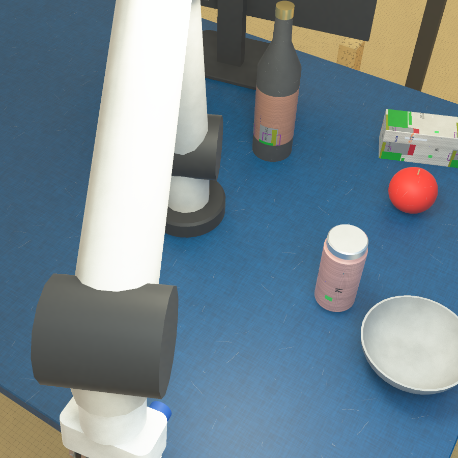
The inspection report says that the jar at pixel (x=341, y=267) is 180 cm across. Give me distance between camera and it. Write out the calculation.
180 cm can't be right, so I'll go by the picture.
Physical size ≈ 6.2 cm
Endpoints: (320, 262), (362, 273)
Size in pixels = √((362 - 320)² + (273 - 262)²) = 43 px
Focal length ≈ 670 px
Distance = focal length · physical size / size in pixels = 670 · 6.2 / 43 = 96.6 cm
